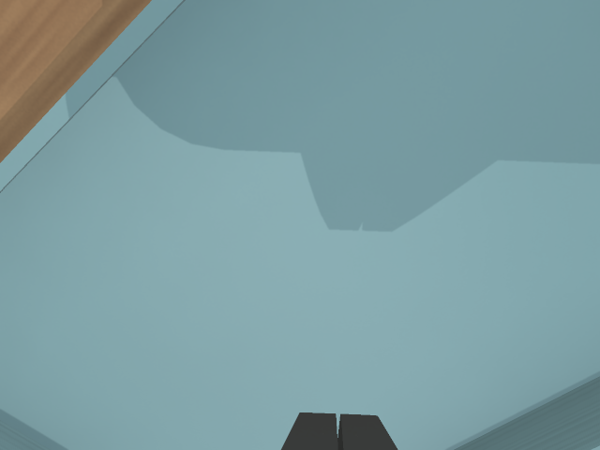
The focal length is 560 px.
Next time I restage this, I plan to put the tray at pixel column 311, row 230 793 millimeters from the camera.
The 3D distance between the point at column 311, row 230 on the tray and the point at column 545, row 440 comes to 100 millimeters.
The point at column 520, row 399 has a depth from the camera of 179 millimeters.
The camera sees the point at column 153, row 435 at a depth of 190 millimeters.
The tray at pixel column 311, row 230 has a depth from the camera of 147 millimeters.
